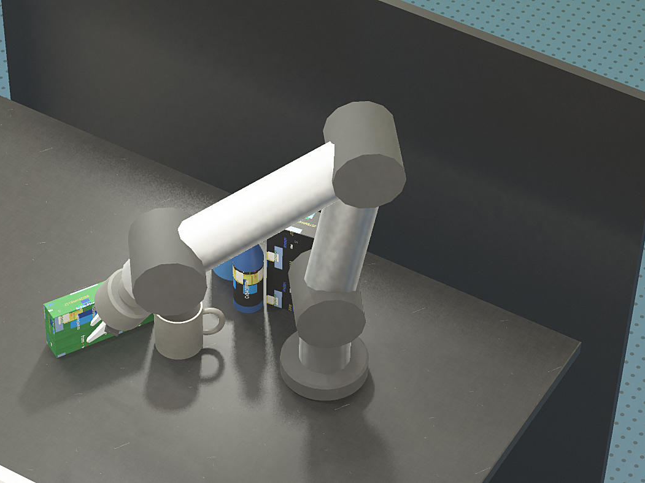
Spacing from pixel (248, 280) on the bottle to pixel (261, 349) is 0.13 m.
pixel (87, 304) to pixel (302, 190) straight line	0.58 m.
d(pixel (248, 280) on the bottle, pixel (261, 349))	0.13 m.
